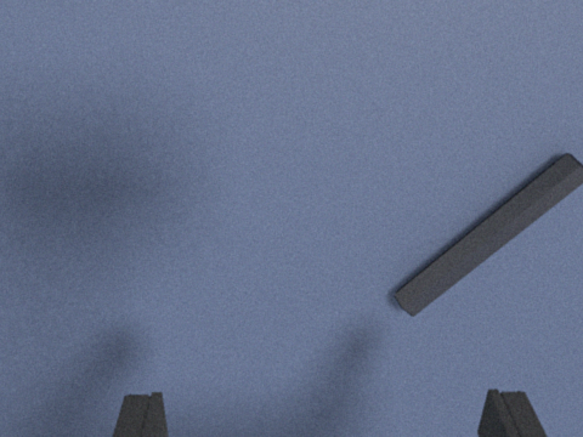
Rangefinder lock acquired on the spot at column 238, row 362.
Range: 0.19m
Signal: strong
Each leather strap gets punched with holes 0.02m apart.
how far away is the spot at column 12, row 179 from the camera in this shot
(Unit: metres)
0.15m.
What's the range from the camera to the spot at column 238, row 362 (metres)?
0.19m.
